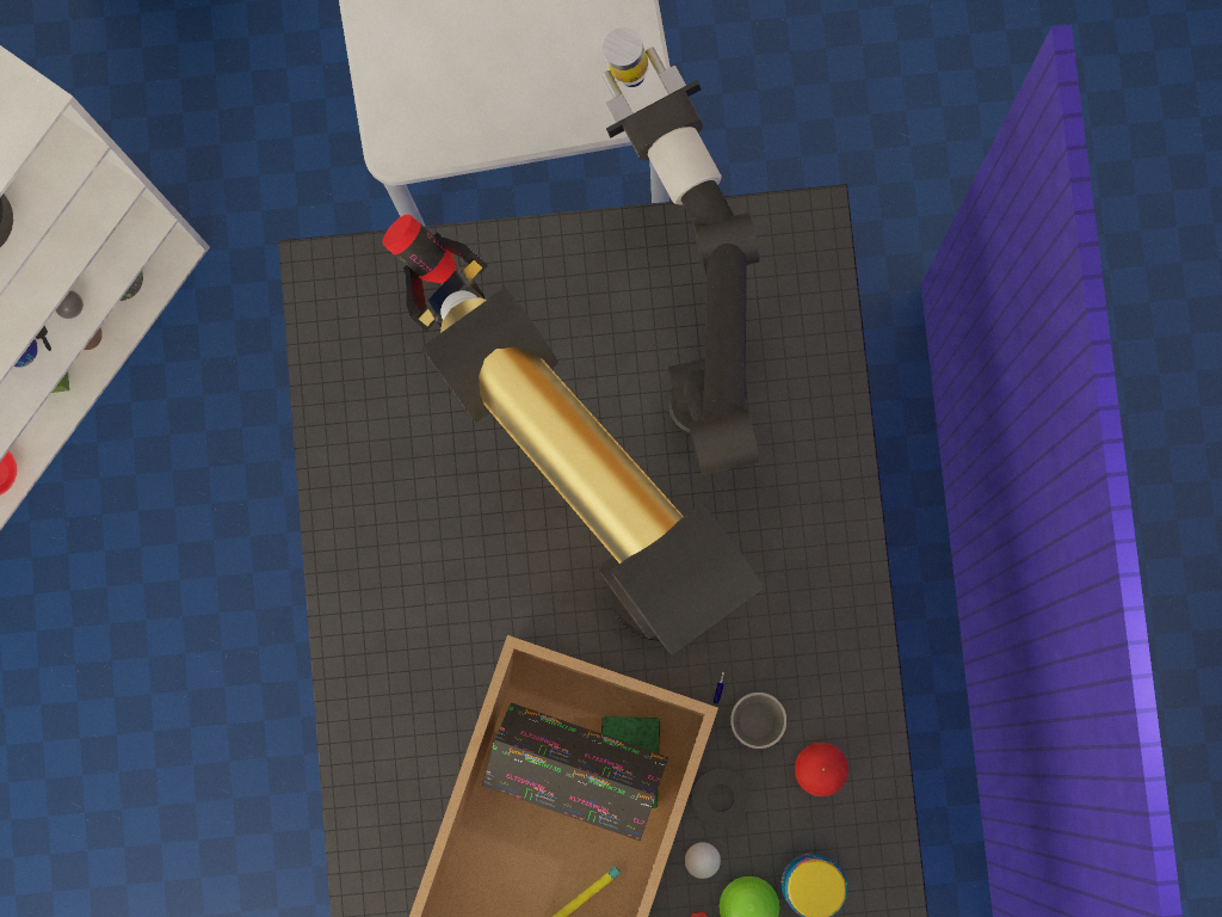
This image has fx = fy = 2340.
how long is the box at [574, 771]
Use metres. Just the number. 0.19
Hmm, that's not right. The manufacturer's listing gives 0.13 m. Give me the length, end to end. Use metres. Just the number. 0.13
